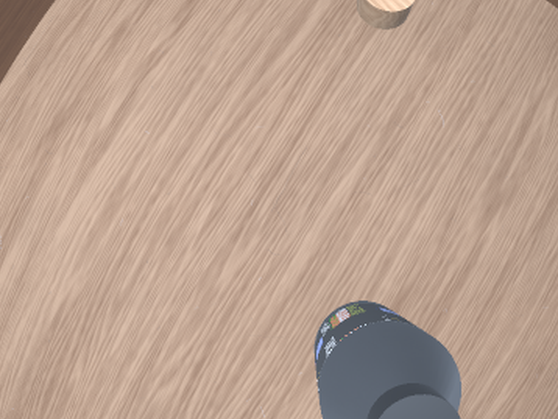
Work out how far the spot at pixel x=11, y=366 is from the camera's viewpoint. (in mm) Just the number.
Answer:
278
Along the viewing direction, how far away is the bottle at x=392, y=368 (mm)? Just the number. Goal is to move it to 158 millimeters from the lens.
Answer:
149
